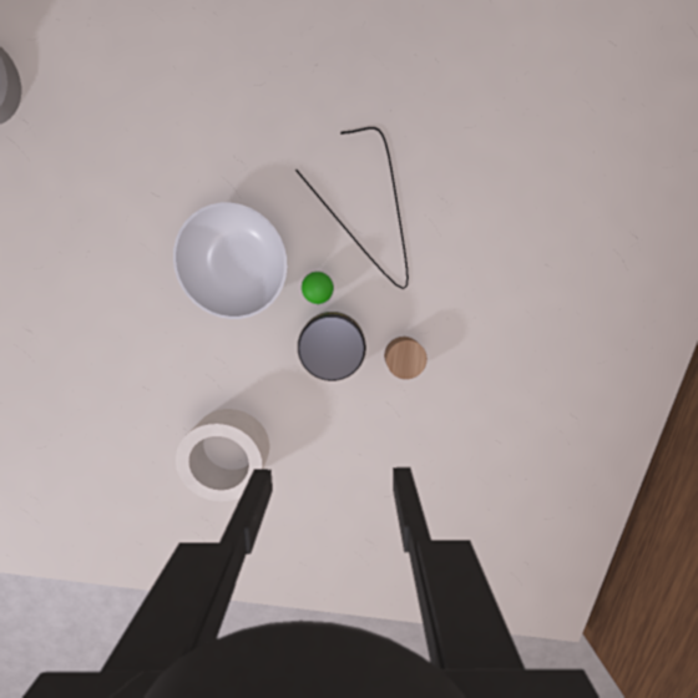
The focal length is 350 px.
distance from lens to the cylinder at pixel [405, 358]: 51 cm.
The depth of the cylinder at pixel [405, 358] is 51 cm.
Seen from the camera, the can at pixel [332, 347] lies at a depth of 49.6 cm.
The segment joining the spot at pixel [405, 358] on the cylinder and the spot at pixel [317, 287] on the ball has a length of 16.5 cm.
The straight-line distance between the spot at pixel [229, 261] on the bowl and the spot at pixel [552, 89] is 50 cm.
